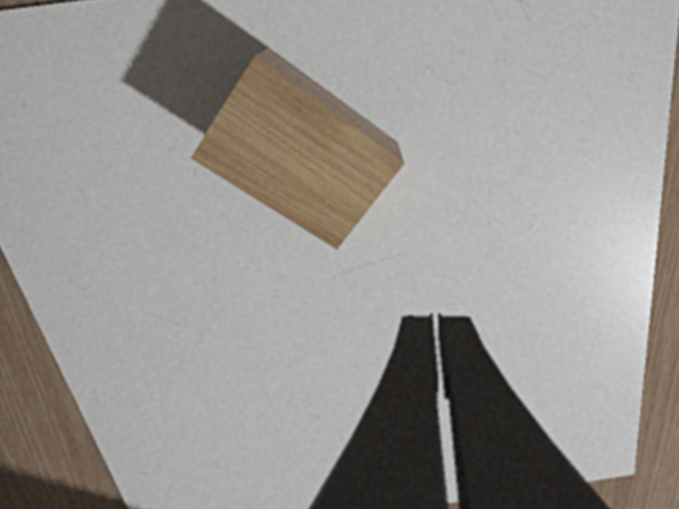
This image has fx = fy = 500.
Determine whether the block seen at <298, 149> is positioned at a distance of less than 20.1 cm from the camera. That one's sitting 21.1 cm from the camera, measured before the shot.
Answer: no
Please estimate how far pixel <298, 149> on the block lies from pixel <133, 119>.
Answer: 8.8 cm
